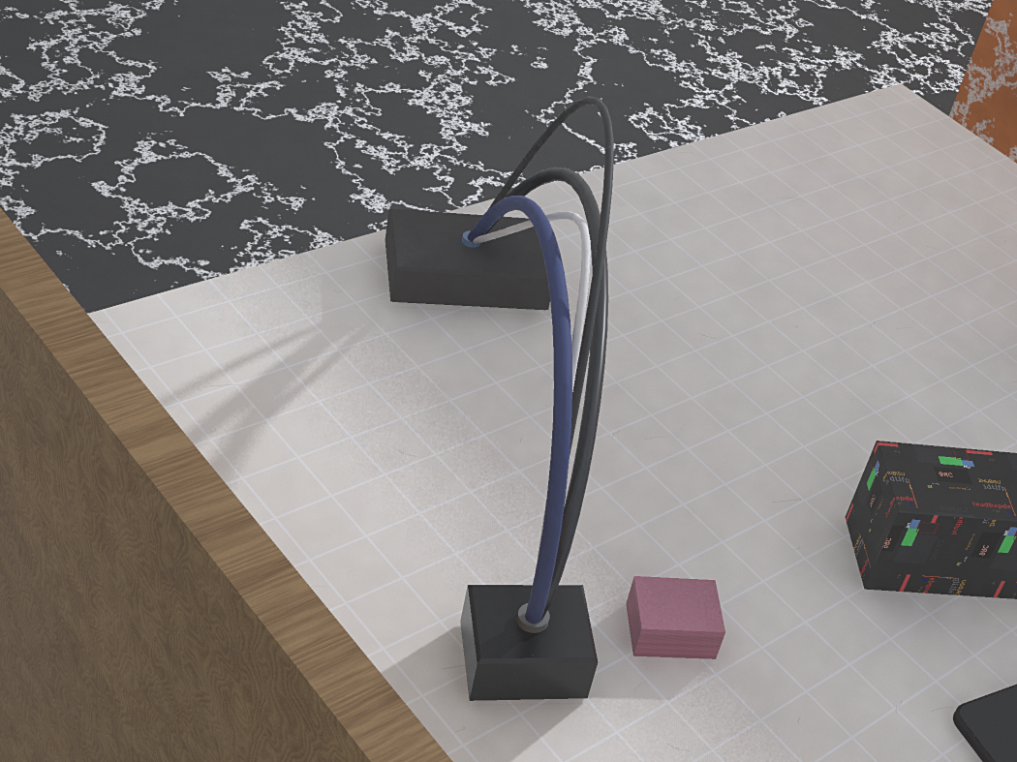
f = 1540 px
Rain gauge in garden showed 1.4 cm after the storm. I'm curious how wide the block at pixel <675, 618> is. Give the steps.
Distance ≈ 90.0 cm
Endpoints: (628, 615), (722, 619)
Apparent size = √((722 − 628)² + (619 − 615)²) = 94 px
Physical size = distance × apparent size ÷ focal length = 90.0 × 94 ÷ 1540 = 5.5 cm
